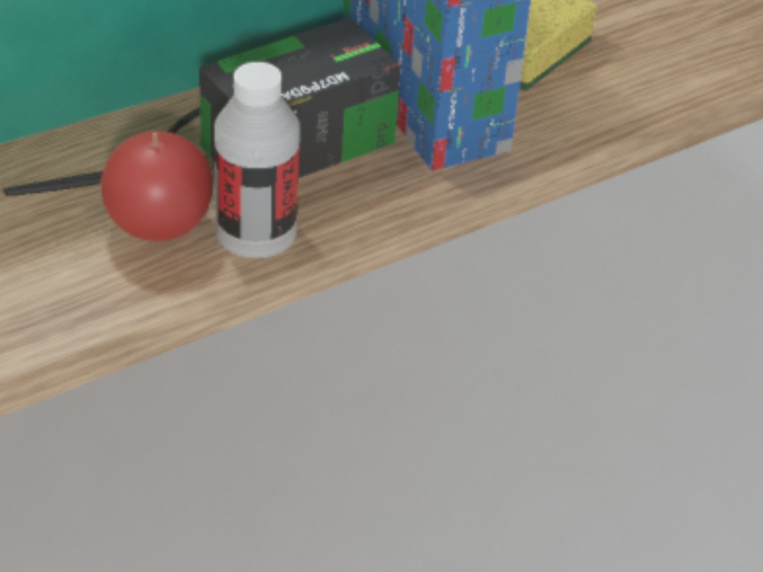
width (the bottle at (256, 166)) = 53 mm
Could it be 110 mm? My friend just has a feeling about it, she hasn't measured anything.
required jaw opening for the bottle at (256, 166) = 53 mm
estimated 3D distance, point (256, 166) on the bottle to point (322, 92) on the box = 103 mm
